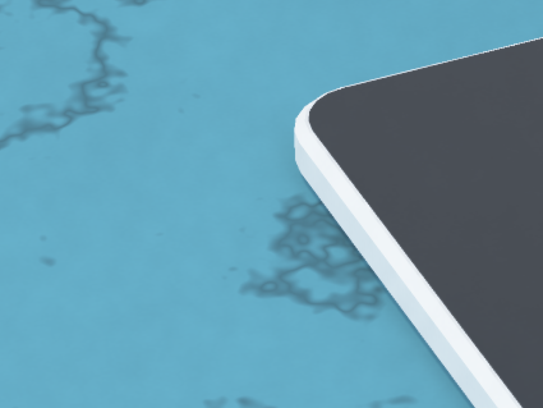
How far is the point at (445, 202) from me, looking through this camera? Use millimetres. Looks like 547 millimeters.
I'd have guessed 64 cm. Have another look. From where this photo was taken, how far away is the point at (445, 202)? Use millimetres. Looks like 547 millimeters.
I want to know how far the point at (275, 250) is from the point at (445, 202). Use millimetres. About 25 millimeters, straight-line.
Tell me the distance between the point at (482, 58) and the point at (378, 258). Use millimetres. 47 millimeters or so.
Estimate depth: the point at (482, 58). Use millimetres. Depth: 577 millimeters.
